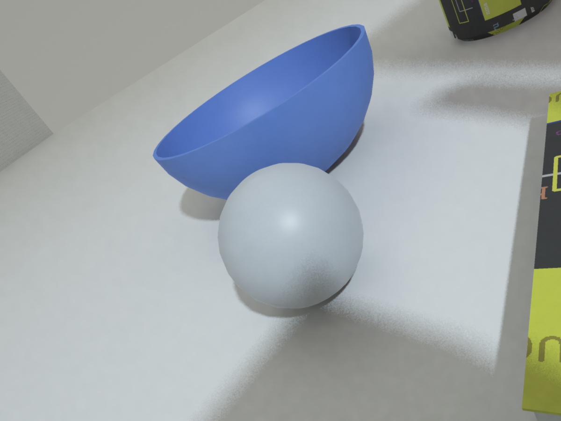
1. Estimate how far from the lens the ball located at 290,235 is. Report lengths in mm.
It's 172 mm away.
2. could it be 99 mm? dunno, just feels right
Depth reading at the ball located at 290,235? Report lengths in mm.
172 mm.
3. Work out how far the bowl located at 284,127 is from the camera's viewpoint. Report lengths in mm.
It's about 258 mm away.
